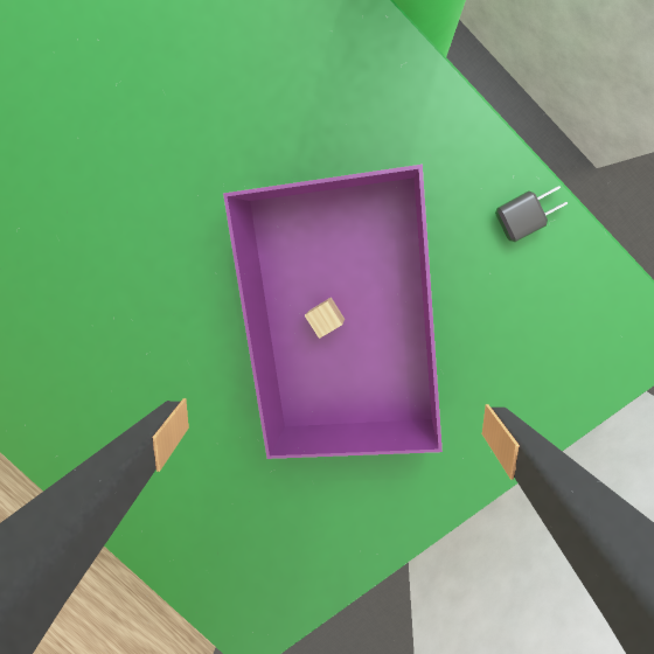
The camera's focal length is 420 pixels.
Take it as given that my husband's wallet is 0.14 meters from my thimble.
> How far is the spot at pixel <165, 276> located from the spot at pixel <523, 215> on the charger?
~0.296 meters
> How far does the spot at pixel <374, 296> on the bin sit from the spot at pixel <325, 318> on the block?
~0.046 meters
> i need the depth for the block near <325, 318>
~0.336 meters
